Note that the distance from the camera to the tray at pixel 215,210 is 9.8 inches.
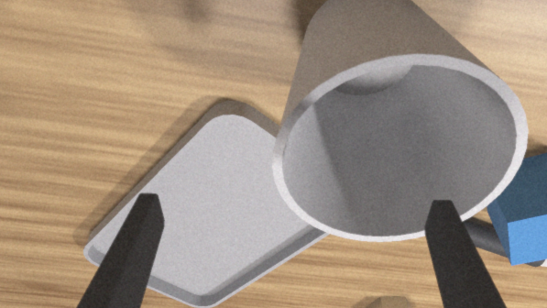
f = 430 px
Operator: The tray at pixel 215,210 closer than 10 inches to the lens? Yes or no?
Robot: Yes
